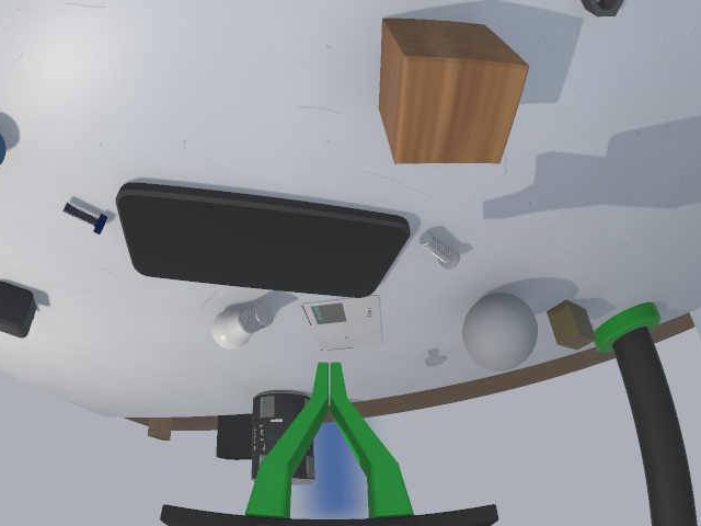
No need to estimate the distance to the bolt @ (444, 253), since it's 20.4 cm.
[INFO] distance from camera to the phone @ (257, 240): 18.4 cm
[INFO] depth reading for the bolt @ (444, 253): 20.4 cm
